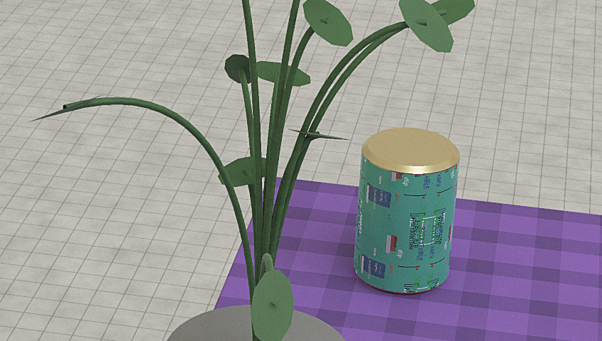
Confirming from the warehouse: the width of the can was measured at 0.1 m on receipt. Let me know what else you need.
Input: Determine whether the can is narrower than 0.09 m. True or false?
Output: false
